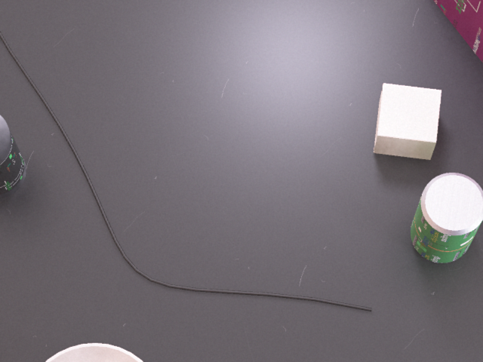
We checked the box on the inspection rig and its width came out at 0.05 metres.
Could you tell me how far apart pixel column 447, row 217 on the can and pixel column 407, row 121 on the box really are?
0.11 metres
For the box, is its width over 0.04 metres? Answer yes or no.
yes
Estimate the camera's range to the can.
1.22 metres
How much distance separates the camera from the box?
1.29 metres
